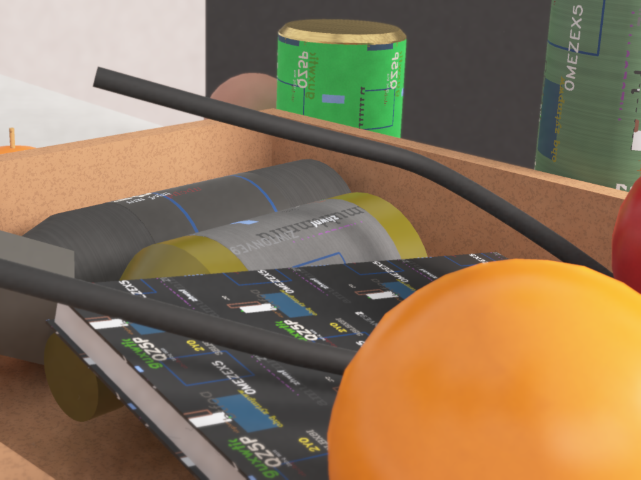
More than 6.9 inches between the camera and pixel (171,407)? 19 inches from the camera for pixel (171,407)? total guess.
yes

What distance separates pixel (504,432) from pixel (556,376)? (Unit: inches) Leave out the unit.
0.5

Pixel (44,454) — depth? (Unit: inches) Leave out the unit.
14.3

